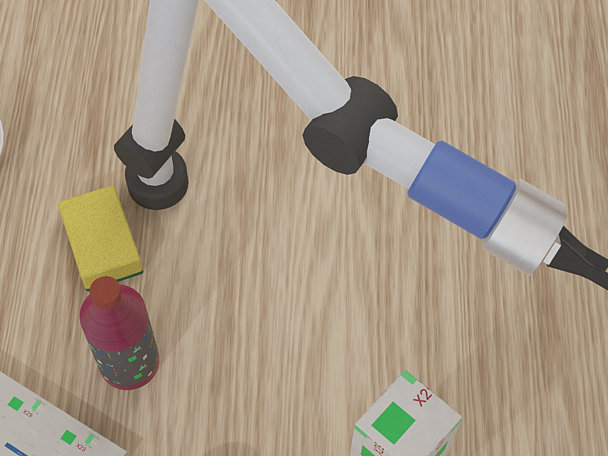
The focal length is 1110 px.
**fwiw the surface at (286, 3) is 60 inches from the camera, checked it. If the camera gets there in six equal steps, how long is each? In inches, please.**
10 inches.

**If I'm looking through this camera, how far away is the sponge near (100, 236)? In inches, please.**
51.3 inches.

